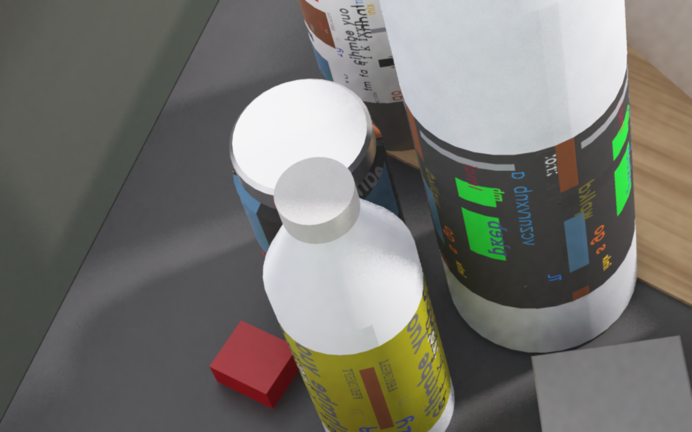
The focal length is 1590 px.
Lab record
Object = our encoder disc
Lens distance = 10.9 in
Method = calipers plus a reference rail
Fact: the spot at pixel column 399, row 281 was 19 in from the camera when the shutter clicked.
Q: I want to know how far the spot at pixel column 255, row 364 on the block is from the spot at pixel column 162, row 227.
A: I get 3.4 in.
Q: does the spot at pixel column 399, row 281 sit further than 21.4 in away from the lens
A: Nope
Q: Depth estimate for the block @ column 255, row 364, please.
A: 22.7 in.
